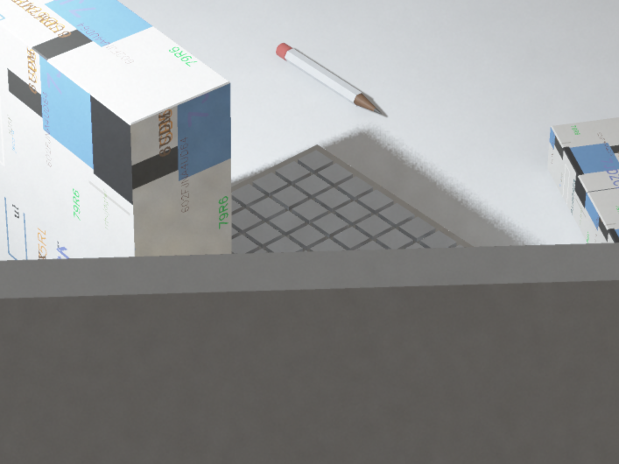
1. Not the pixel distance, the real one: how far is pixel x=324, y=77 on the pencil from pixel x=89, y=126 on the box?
0.39 metres
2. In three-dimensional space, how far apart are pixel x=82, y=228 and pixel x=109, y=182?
0.05 metres
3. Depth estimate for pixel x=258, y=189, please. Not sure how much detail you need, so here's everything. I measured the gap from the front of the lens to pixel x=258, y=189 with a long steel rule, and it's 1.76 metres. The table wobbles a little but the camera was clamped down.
1.76 metres
